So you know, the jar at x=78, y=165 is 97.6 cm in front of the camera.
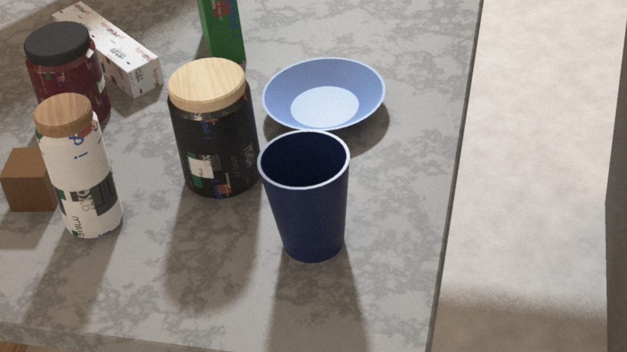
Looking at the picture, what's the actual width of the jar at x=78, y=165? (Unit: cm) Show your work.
Depth = 97.6 cm (your figure)
Endpoints: (49, 173), (108, 157)
Size in the image = √((108 − 49)² + (173 − 157)²) = 61 px
Focal length ≈ 990 px
True size = depth × size in the image ÷ focal length = 97.6 × 61 ÷ 990 = 6.0 cm
